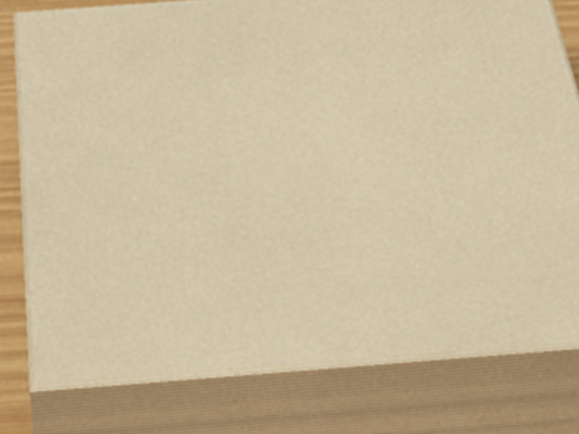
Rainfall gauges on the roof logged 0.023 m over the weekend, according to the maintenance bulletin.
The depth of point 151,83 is 0.587 m.
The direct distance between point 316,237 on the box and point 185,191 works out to 0.025 m.
